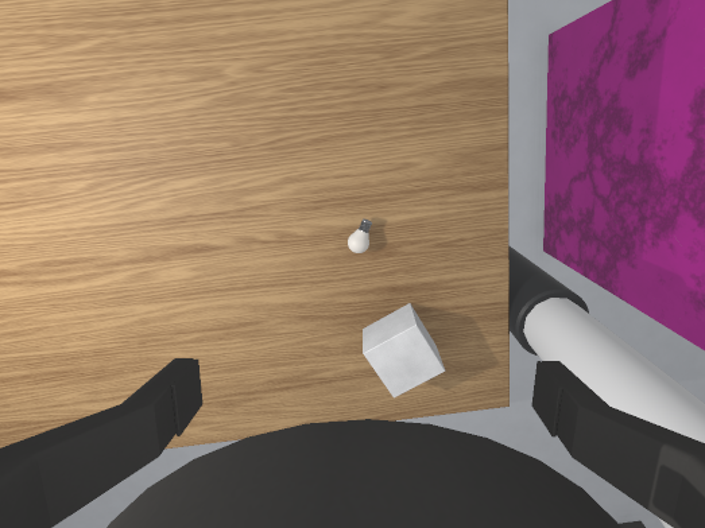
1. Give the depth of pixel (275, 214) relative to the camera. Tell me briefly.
The camera is separated from pixel (275, 214) by 407 millimeters.
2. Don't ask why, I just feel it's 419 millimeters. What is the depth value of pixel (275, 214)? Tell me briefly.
The depth of pixel (275, 214) is 407 millimeters.
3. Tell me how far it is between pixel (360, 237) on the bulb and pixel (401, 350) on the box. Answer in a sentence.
Taking depth into account, pixel (360, 237) on the bulb and pixel (401, 350) on the box are 130 millimeters apart.
